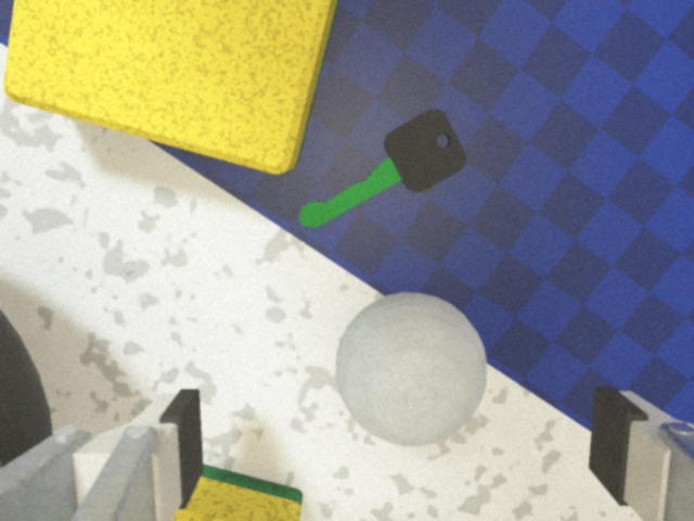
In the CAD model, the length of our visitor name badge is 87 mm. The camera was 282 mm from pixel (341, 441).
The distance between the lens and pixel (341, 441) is 282 mm.
